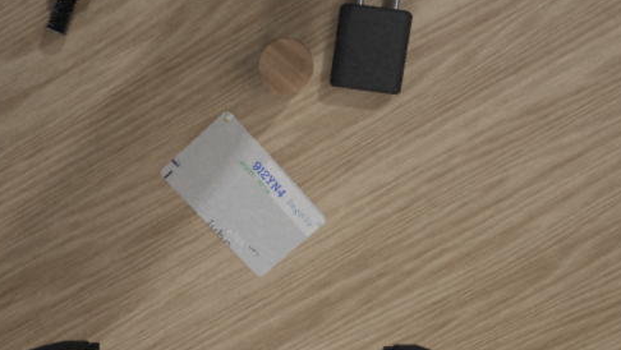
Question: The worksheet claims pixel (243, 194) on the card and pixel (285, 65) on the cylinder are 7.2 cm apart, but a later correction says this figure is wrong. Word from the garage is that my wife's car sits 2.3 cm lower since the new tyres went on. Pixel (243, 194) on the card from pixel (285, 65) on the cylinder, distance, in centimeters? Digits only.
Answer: 8.2

